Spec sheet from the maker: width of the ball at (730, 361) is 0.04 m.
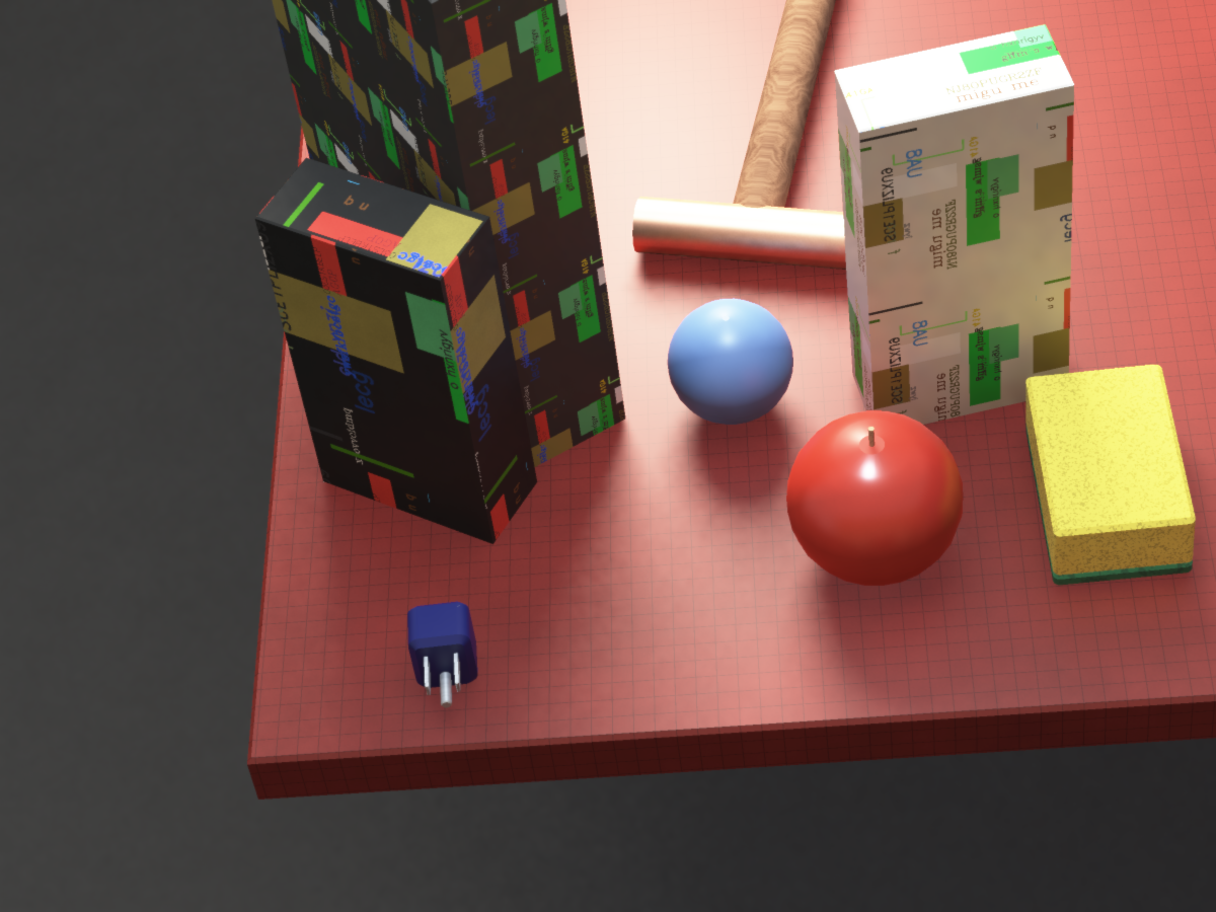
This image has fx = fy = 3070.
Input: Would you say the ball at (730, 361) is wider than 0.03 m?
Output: Yep
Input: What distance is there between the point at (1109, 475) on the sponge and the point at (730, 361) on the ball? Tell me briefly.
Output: I get 0.13 m.
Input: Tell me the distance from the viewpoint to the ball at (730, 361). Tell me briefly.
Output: 0.98 m.
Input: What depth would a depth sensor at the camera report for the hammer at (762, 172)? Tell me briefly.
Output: 1.06 m from the camera.
